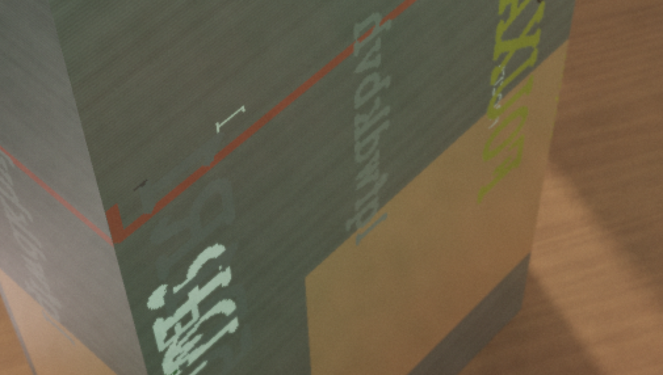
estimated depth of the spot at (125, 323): 172 millimetres
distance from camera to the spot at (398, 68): 185 millimetres
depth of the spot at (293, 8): 156 millimetres
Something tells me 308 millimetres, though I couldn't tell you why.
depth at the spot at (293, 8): 156 millimetres
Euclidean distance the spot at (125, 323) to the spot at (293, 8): 47 millimetres
